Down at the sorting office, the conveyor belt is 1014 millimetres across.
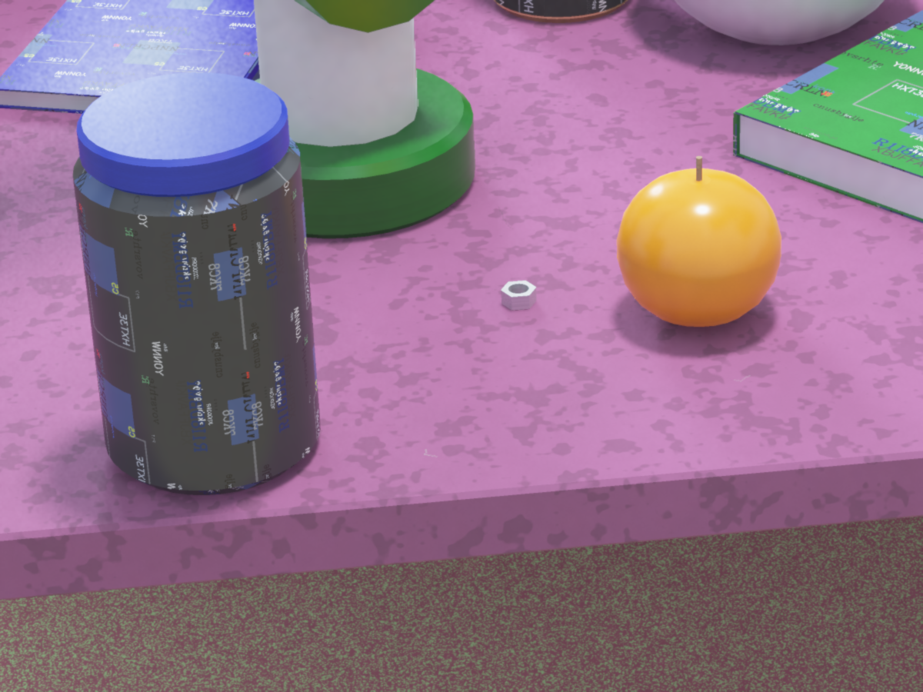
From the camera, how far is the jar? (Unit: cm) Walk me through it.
Real span: about 15.8 cm
Edge pixels: (175, 74), (224, 493)
Span in the image = sqrt((224 - 175)^2 + (493 - 74)^2) = 422 px
Focal length: about 2870 px
Depth = focal length * real span / span in the image = 2870 * 15.8 / 422 = 107.5 cm
